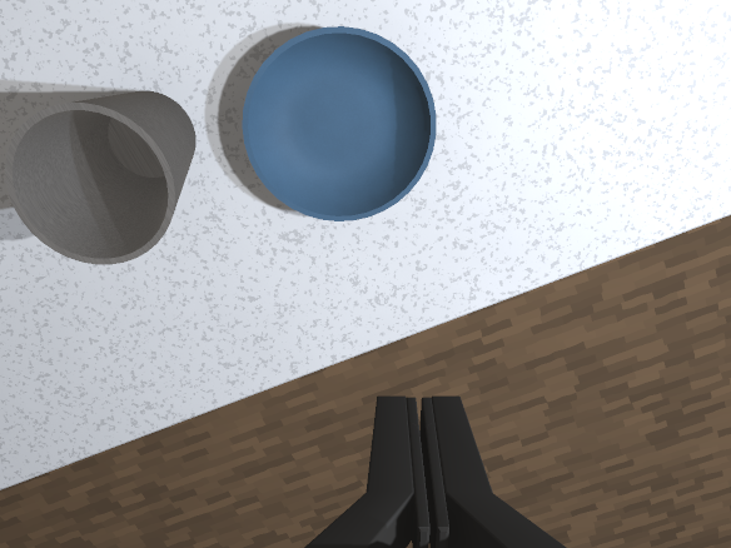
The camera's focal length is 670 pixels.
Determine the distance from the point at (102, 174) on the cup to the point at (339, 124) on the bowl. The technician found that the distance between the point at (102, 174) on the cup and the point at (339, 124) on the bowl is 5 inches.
5 inches
